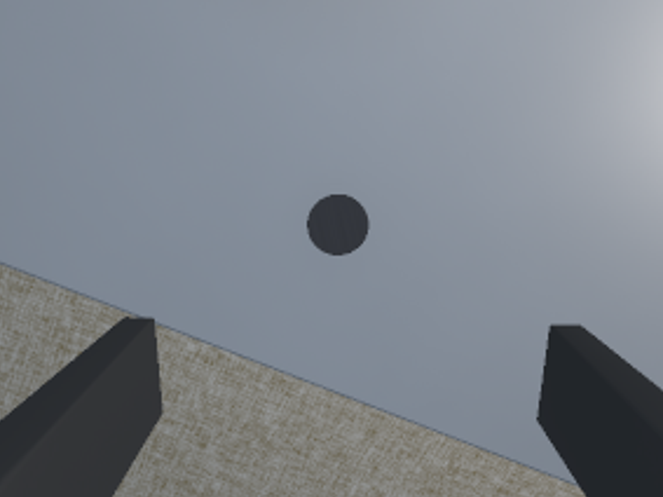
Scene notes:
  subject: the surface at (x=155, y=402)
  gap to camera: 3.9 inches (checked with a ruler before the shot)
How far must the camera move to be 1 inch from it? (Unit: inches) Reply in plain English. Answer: That would be 2.9 inches.
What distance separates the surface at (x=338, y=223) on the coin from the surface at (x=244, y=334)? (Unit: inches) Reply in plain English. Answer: It comes to 2.4 inches.
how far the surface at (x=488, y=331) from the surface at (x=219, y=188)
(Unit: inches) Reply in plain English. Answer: I get 4.9 inches.
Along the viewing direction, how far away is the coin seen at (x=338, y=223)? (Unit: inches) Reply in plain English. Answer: 7.9 inches.
